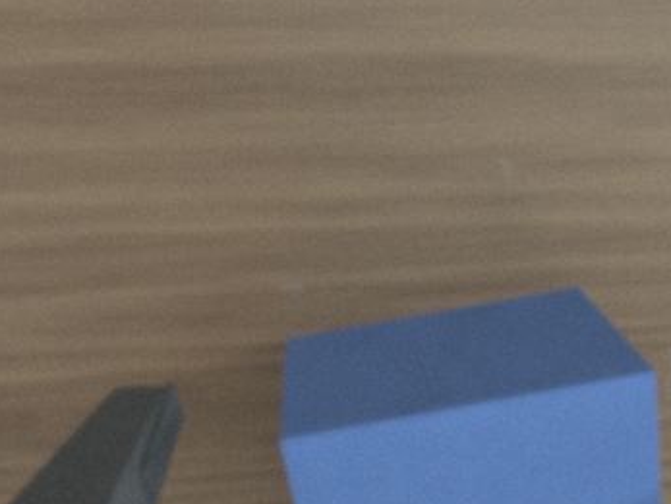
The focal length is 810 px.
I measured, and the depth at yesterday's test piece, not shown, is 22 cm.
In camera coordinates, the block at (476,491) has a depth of 10 cm.
